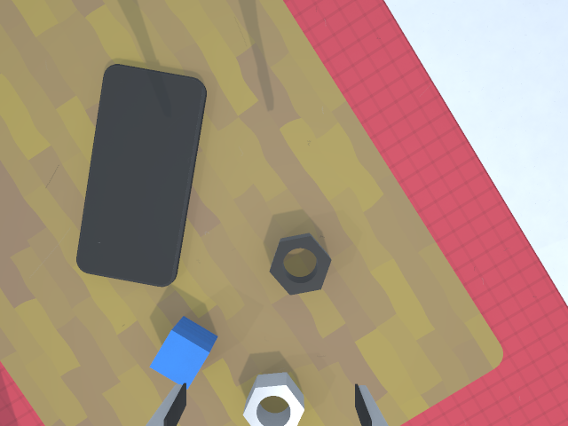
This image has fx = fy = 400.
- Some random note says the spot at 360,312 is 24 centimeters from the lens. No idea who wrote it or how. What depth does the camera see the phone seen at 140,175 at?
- 29.1 centimeters
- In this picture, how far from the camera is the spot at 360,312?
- 30.2 centimeters
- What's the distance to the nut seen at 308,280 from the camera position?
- 28.5 centimeters
